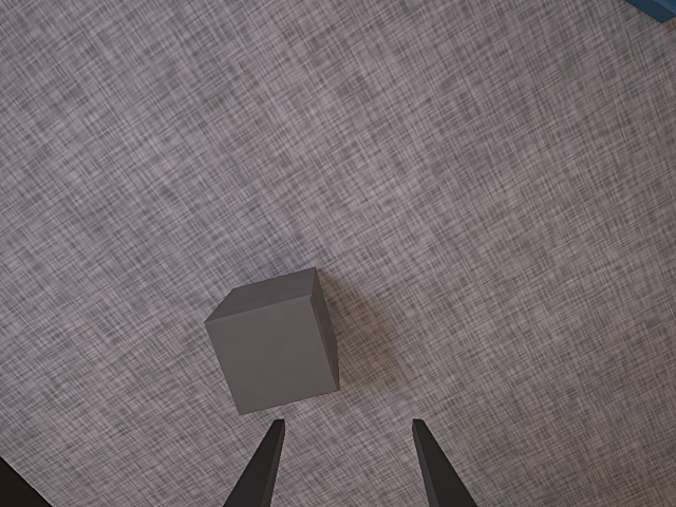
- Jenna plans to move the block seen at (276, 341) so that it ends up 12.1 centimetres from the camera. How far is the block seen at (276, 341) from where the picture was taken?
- Roughly 15.1 centimetres.
